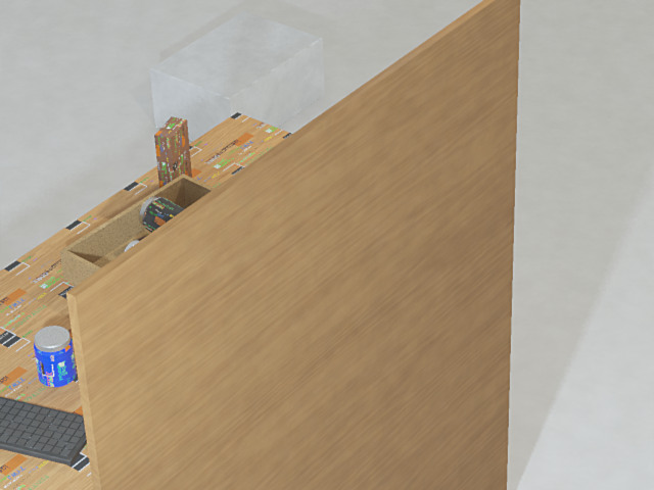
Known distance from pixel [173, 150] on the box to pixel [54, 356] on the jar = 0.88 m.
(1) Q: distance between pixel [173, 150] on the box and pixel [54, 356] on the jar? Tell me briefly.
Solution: 0.88 m, going by the figure you gave.
